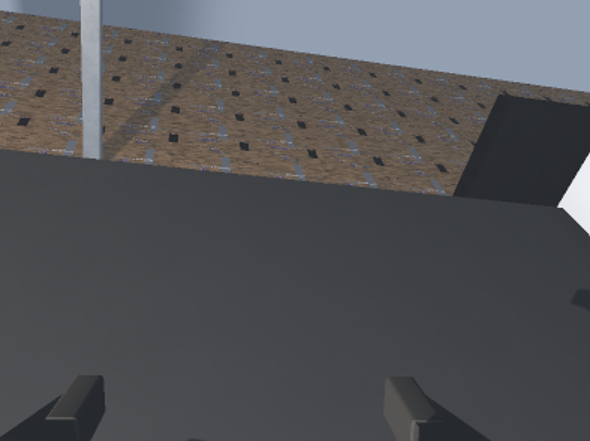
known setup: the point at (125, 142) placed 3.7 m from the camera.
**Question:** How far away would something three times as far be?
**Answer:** 11.1 m

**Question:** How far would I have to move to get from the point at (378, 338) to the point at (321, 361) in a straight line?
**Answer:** 0.107 m

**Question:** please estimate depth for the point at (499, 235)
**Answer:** 1.128 m

